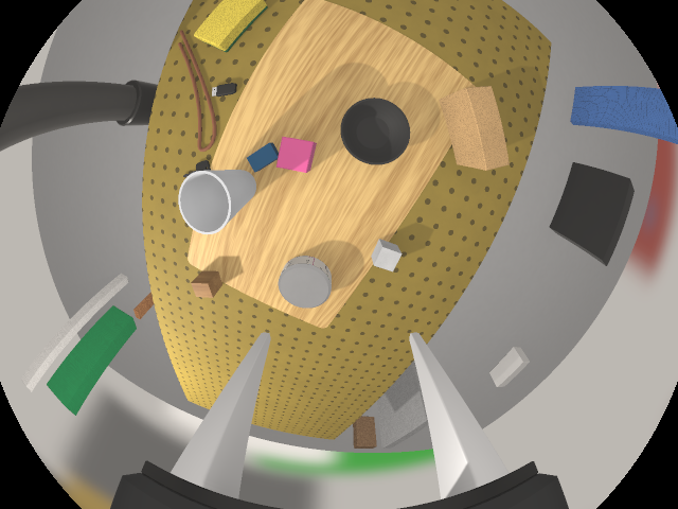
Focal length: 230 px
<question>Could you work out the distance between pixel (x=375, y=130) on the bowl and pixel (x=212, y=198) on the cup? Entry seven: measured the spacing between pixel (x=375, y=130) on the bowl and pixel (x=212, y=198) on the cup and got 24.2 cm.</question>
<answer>You said it's 24.2 cm.</answer>
